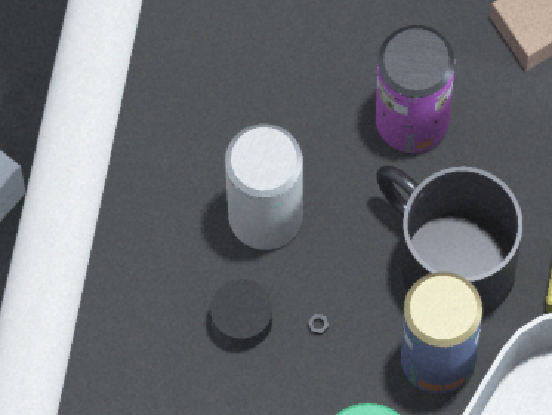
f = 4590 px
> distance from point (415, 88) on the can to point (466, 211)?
0.14 m
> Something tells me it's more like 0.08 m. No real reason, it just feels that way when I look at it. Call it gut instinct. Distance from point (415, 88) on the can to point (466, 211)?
0.14 m
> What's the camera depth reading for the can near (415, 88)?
3.16 m
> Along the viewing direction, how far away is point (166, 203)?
3.28 m
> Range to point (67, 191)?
2.67 m
